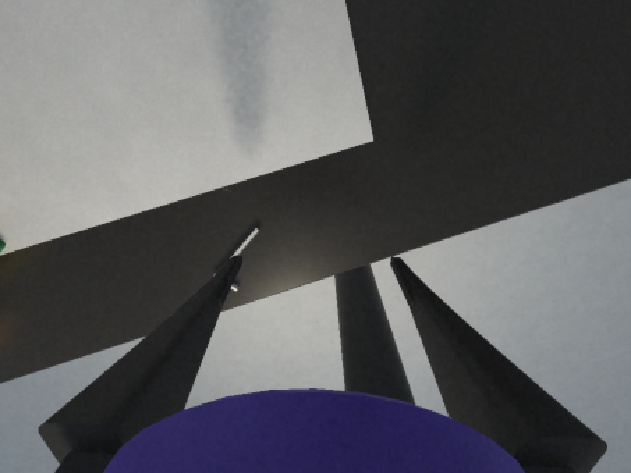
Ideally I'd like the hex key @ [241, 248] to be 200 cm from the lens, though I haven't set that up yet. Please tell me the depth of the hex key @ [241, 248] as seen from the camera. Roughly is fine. approximately 17 cm
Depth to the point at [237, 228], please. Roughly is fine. approximately 17 cm
